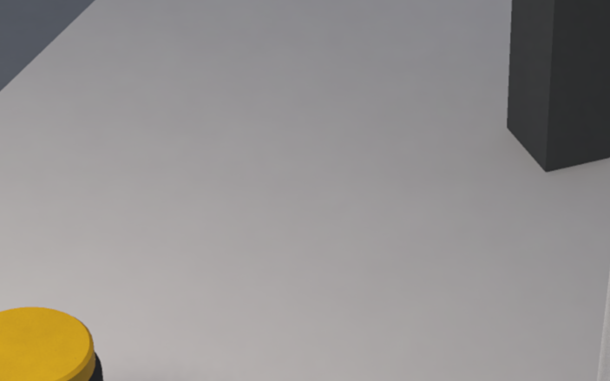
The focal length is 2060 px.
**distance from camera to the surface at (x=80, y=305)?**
About 1282 millimeters.

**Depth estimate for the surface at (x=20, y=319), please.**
Somewhere near 1108 millimeters.

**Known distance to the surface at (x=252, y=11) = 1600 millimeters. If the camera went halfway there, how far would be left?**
It works out to 800 millimeters.

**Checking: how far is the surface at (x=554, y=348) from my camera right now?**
The depth is 1241 millimeters.

